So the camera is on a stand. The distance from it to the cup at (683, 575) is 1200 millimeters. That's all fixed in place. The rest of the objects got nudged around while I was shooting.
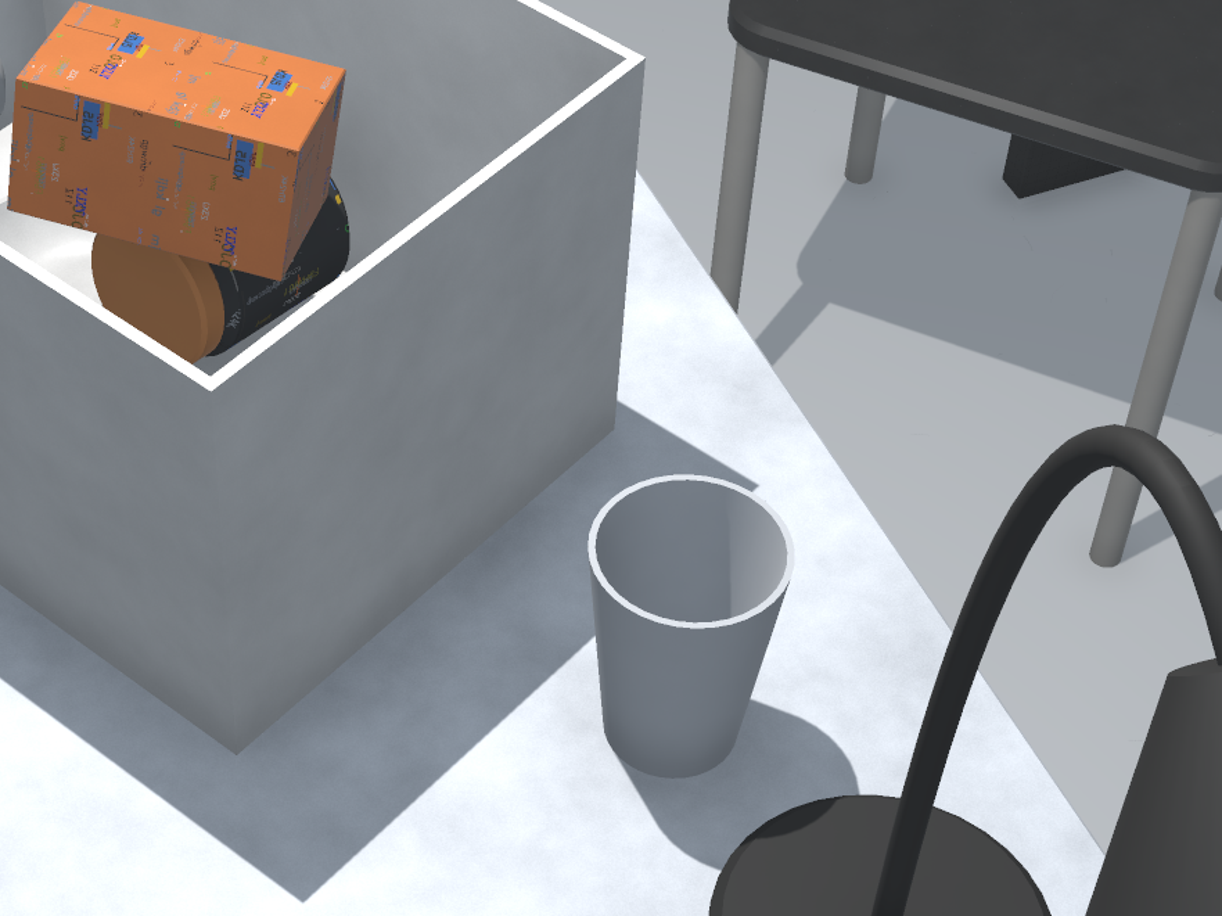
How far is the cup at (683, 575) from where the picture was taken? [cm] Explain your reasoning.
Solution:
Distance = 120.0 cm (from the question)
There's nothing to calculate: the depth is 120.0 cm.
